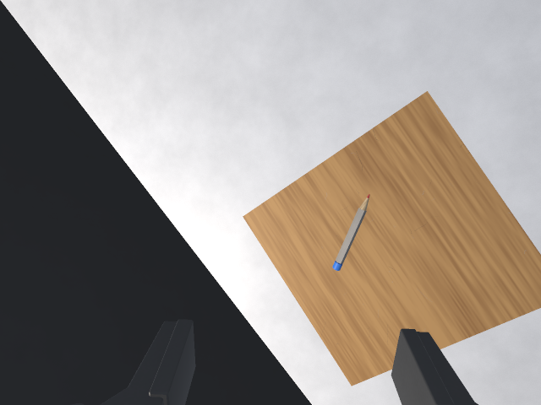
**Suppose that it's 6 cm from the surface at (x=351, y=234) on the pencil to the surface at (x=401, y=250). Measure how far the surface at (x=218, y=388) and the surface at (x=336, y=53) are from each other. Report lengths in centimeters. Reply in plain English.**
The direct distance between the surface at (x=218, y=388) and the surface at (x=336, y=53) works out to 73.8 centimetres.

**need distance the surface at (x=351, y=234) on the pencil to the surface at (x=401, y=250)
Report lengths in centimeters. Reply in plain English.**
The 3D distance between the surface at (x=351, y=234) on the pencil and the surface at (x=401, y=250) comes to 6 centimetres.

